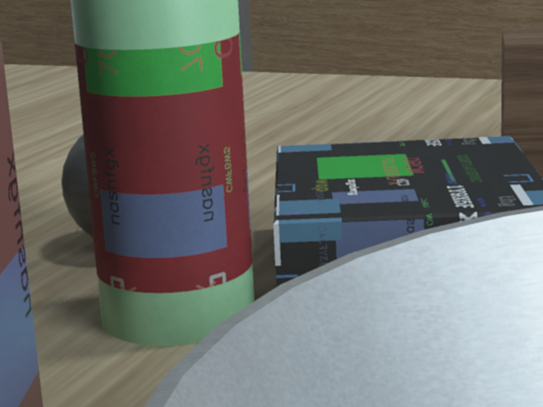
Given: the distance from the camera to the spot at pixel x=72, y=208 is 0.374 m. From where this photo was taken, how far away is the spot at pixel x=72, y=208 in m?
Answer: 0.374 m.
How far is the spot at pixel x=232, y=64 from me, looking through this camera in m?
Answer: 0.298 m.
